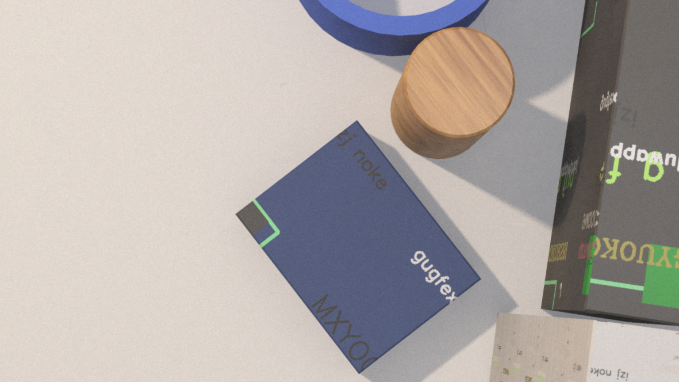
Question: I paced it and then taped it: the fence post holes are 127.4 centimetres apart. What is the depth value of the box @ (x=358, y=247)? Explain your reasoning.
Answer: True size ~ 8.1 cm
Opposite edges: (296, 167), (419, 326)
Size in pixels = sqrt((419 - 296)**2 + (326 - 167)**2) = 201 px
Focal length ~ 1440 px
Distance from the camera = focal length * true size / size in pixels = 1440 * 8.1 / 201 = 58.0 cm
